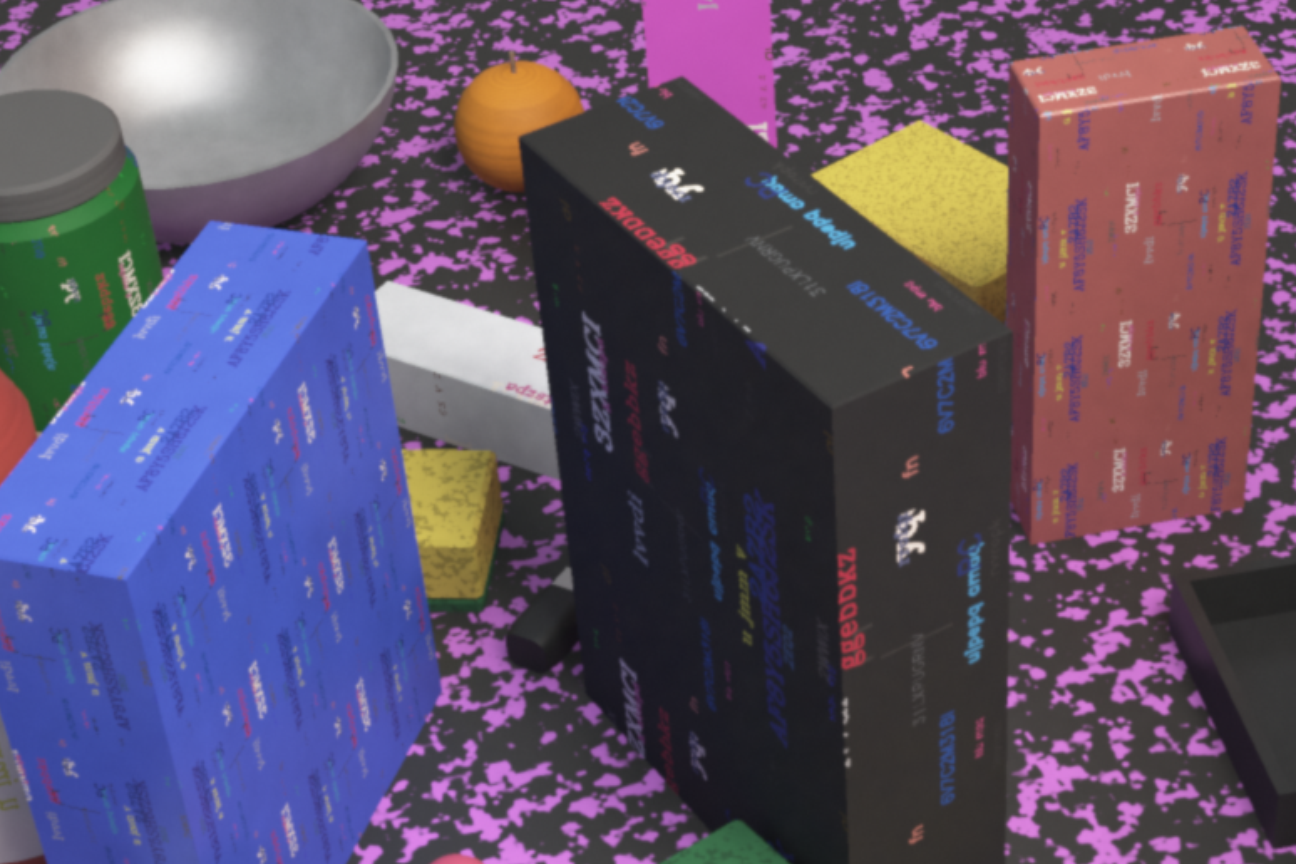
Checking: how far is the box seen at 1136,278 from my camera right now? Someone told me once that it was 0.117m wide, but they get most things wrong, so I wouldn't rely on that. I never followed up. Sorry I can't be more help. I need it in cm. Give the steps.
Actual size ≈ 9.1 cm
Edges: (1006, 282), (1260, 286)
Size in pixels = √((1260 - 1006)² + (286 - 282)²) = 254 px
Focal length ≈ 2770 px
Depth = focal length × actual size / size in pixels = 2770 × 9.1 / 254 = 99.2 cm
